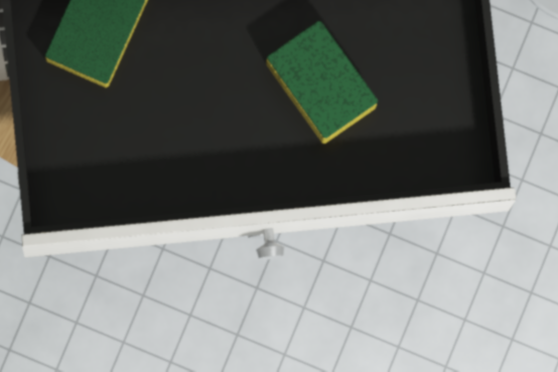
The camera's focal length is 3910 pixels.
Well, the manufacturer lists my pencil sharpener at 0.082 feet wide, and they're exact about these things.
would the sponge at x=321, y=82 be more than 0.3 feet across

no

